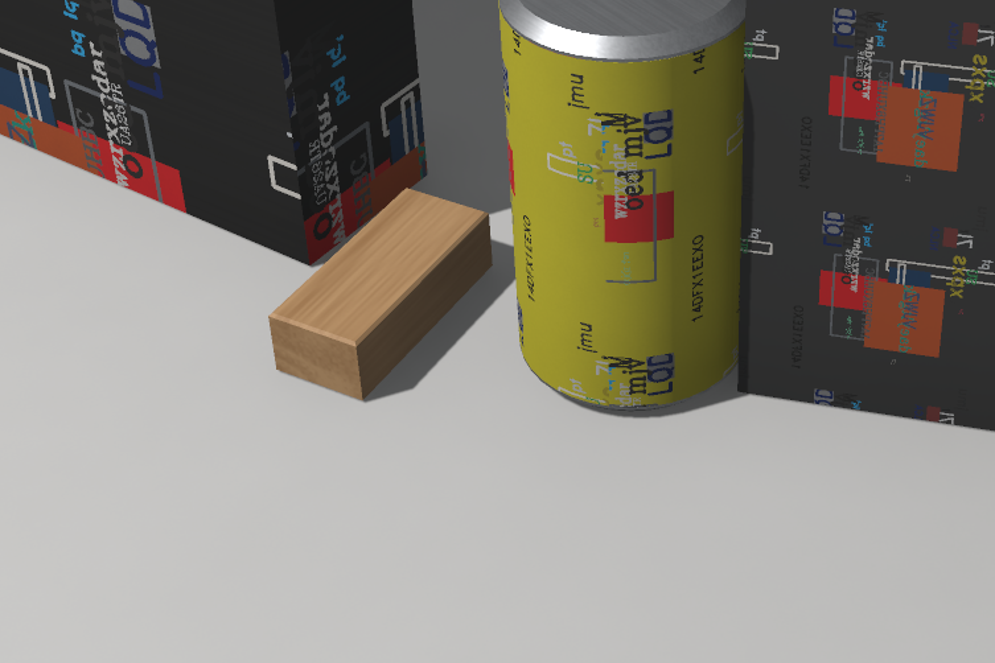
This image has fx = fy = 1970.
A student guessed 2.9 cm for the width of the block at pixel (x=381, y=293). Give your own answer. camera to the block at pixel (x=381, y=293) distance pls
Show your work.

Actual size ≈ 3.5 cm
Edges: (340, 250), (424, 334)
Size in pixels = sqrt((424 - 340)^2 + (334 - 250)^2) = 119 px
Distance = focal length * actual size / size in pixels = 1970 * 3.5 / 119 = 57.9 cm
